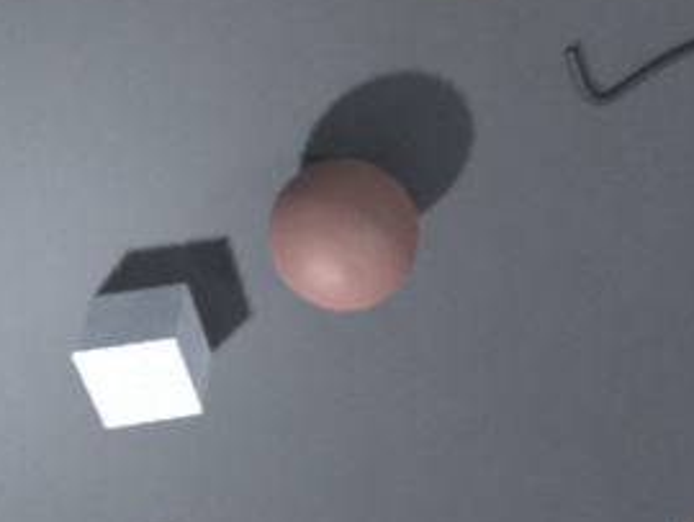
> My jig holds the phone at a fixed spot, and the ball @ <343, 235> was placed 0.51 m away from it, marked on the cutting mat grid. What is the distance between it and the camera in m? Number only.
0.51
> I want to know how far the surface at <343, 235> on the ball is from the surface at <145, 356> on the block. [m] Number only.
0.152
